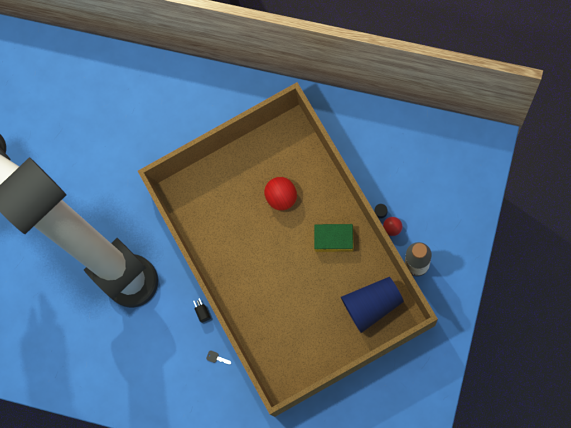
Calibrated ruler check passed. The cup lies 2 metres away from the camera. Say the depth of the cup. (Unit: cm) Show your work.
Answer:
Depth ≈ 200.0 cm (given)
So the depth is 200.0 cm.
